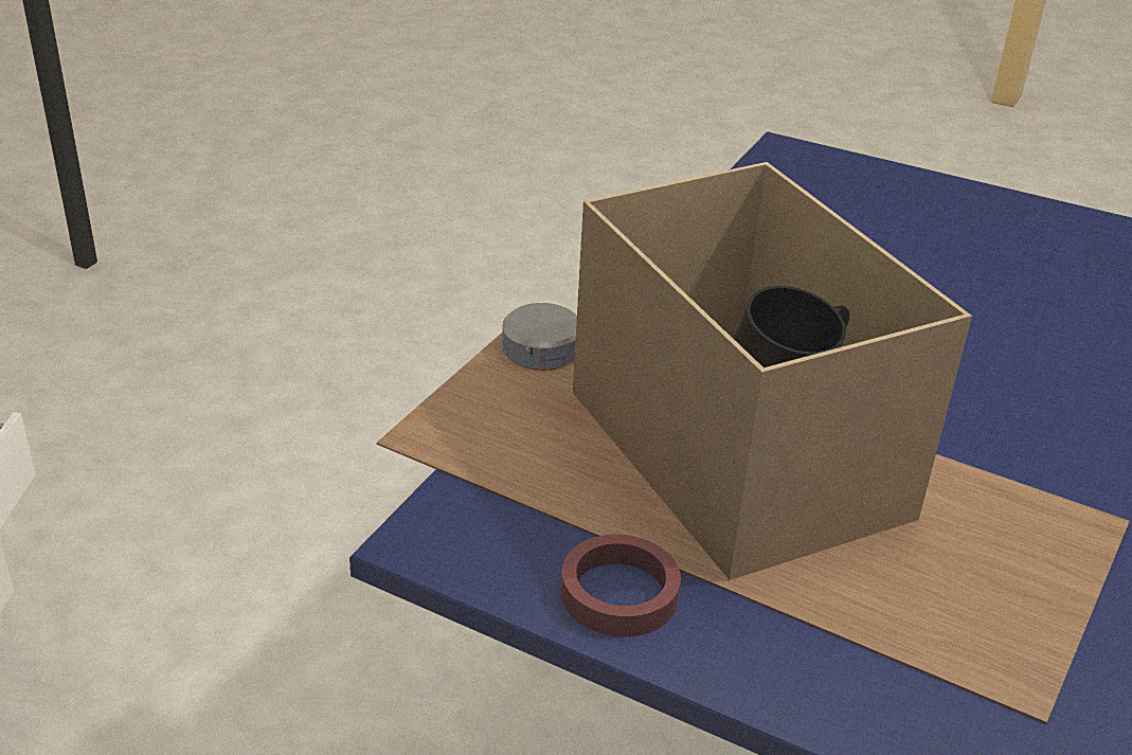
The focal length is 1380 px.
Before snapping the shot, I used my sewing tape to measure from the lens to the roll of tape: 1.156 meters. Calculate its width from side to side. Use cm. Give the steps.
Distance from the camera: about 115.6 cm, as given
Edge pixels: (561, 585), (679, 585)
Span in pixels = 679 - 561 = 118 px
Actual span = distance from the camera * span in pixels / focal length = 115.6 * 118 / 1380 = 9.9 cm
